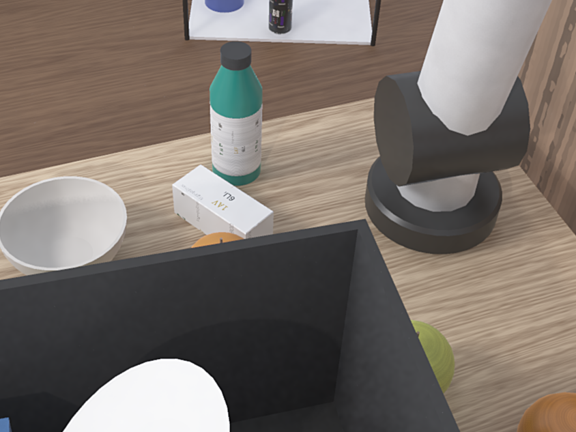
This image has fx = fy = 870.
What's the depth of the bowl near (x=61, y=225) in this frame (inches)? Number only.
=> 34.2
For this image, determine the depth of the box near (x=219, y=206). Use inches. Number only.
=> 33.4
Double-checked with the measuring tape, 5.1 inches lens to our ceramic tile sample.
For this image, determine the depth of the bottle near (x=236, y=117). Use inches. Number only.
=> 33.9
